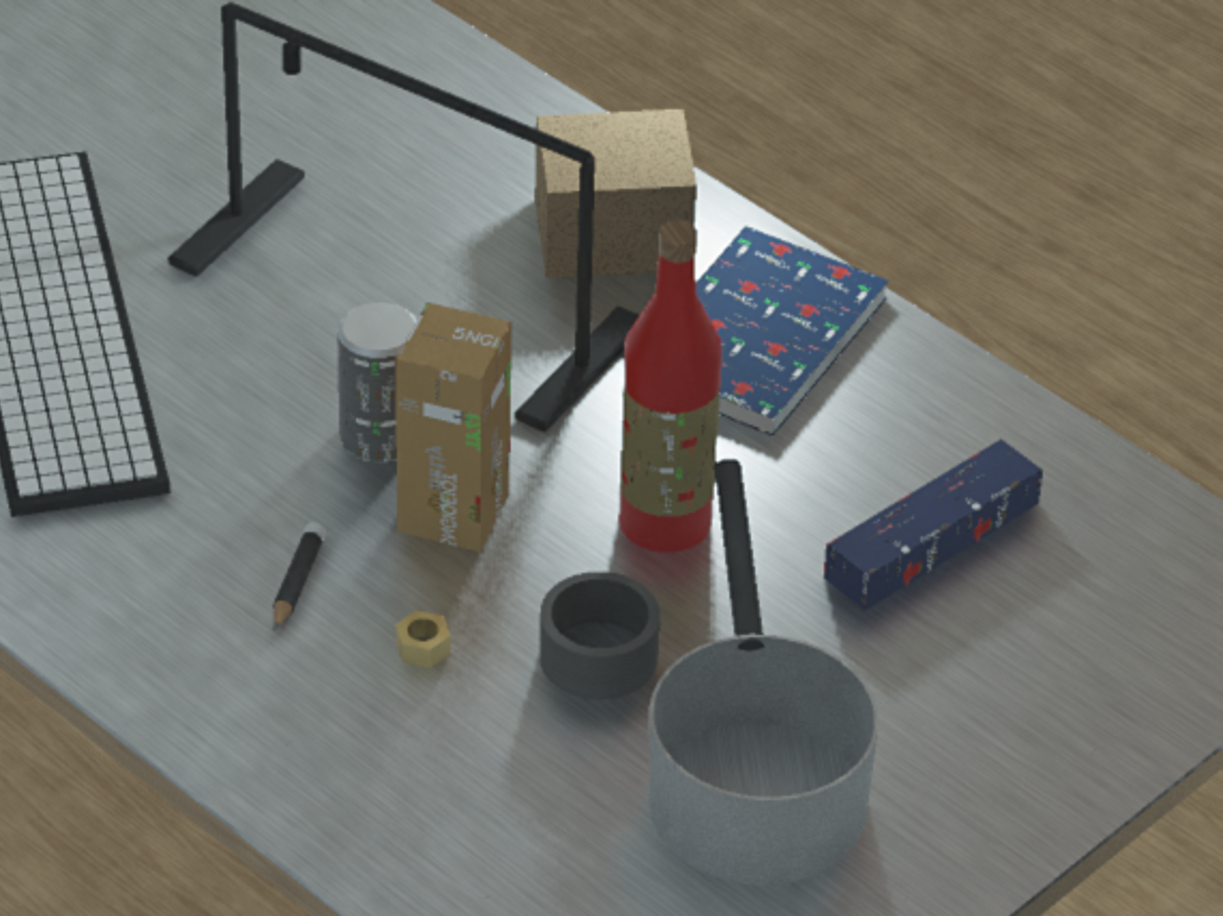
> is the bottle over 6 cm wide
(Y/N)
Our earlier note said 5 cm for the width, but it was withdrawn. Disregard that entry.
Y
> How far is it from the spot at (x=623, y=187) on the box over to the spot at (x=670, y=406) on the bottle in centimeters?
35
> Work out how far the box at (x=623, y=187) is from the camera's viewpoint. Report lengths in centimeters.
377
